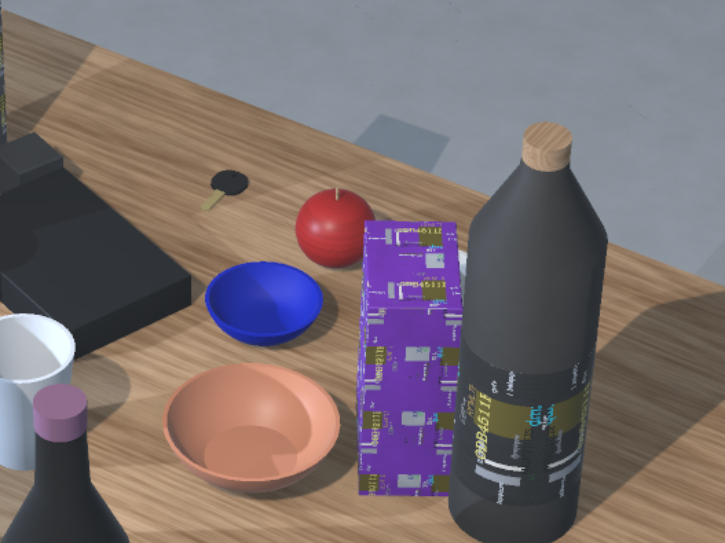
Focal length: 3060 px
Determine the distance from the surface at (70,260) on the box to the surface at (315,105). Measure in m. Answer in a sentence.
The straight-line distance between the surface at (70,260) on the box and the surface at (315,105) is 1.62 metres.

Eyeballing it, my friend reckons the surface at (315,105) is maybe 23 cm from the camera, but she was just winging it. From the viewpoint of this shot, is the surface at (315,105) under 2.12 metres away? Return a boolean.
False

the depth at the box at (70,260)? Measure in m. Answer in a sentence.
Measured from the camera, the box at (70,260) is 2.22 metres away.

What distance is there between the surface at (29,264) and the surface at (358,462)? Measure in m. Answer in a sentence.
The 3D distance between the surface at (29,264) and the surface at (358,462) comes to 0.3 metres.

